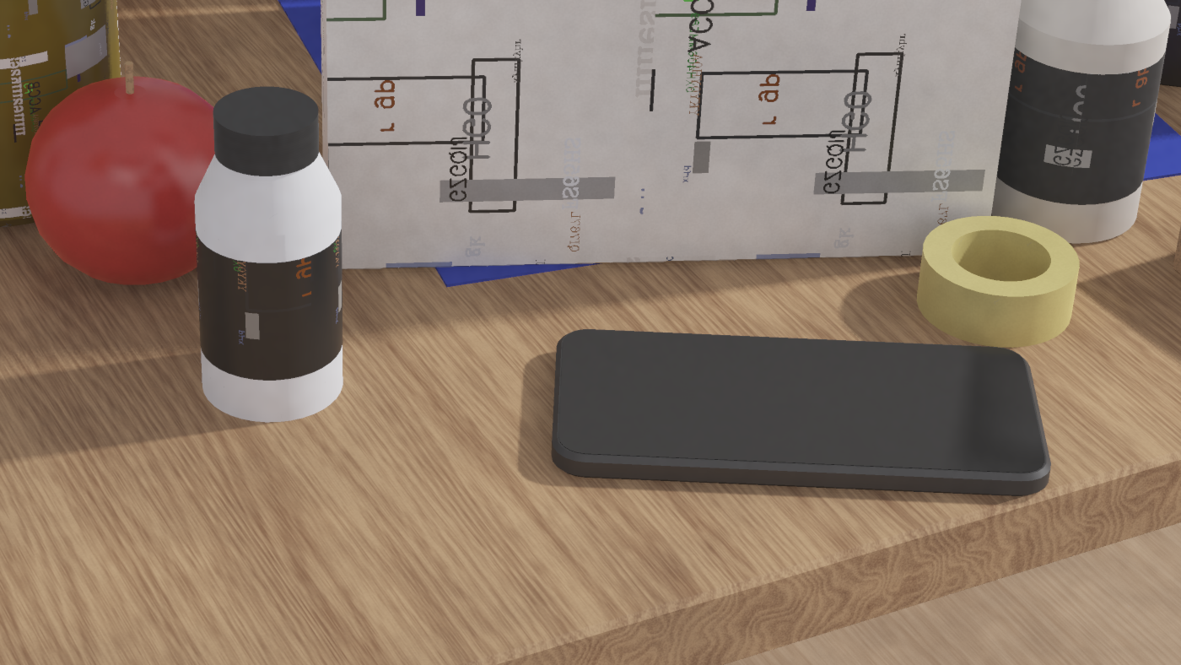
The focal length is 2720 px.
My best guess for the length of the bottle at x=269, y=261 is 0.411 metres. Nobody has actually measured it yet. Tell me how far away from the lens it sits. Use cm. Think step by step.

True span ≈ 10.0 cm
Endpoints: (266, 86), (271, 421)
Span in the image = √((271 - 266)² + (421 - 86)²) = 335 px
Distance = focal length · true span / span in the image = 2720 · 10.0 / 335 = 81.2 cm
